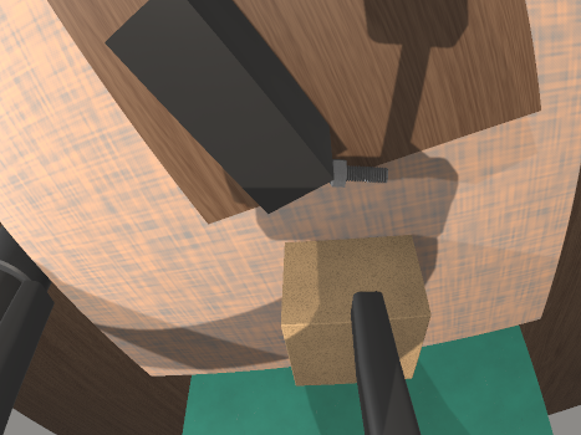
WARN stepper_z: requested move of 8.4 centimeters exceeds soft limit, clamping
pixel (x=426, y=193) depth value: 30.8 centimeters
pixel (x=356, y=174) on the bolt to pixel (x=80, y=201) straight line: 23.4 centimeters
